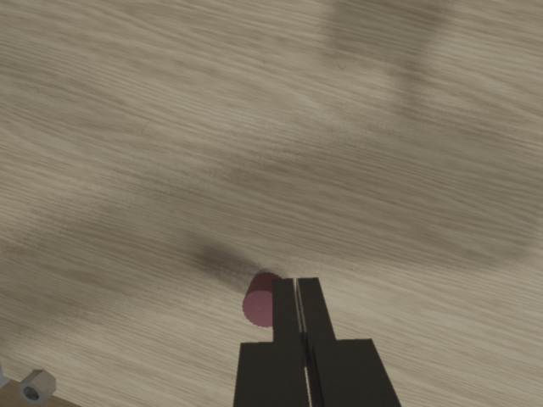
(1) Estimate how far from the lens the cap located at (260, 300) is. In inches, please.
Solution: 7.1 inches.
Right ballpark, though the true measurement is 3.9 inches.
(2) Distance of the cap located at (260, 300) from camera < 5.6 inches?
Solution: Yes.
